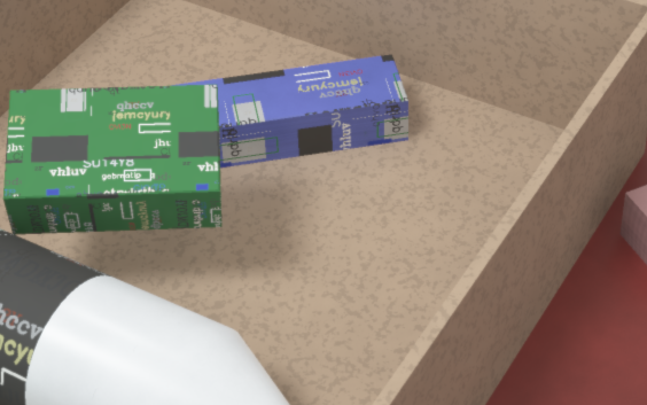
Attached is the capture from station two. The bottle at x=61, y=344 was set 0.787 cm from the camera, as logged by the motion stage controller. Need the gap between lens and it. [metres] 0.787 cm can't be right. It looks like about 0.787 meters.
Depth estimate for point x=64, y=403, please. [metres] roughly 0.786 meters
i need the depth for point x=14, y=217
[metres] roughly 0.854 meters
